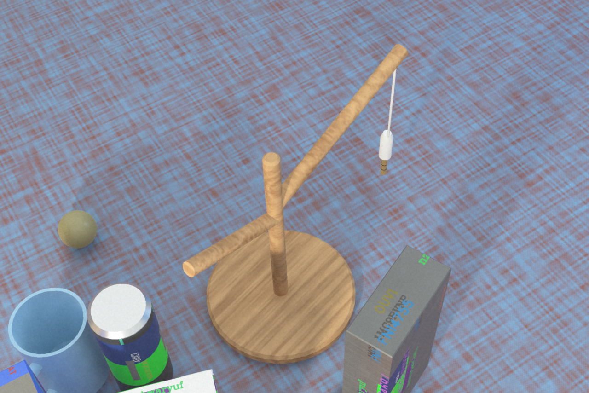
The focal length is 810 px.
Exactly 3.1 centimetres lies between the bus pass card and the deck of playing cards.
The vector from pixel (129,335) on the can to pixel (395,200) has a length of 35.6 centimetres.
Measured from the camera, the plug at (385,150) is 83.1 centimetres away.
